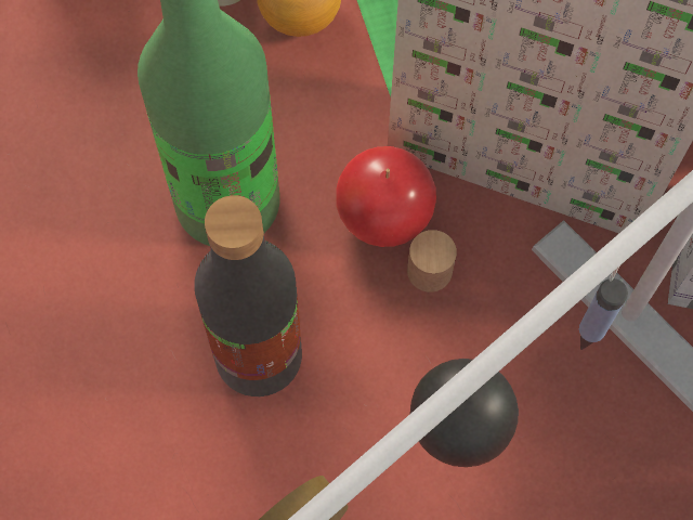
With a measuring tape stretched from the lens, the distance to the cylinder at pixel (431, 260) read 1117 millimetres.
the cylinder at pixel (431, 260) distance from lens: 1117 millimetres
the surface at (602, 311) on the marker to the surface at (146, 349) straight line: 419 millimetres
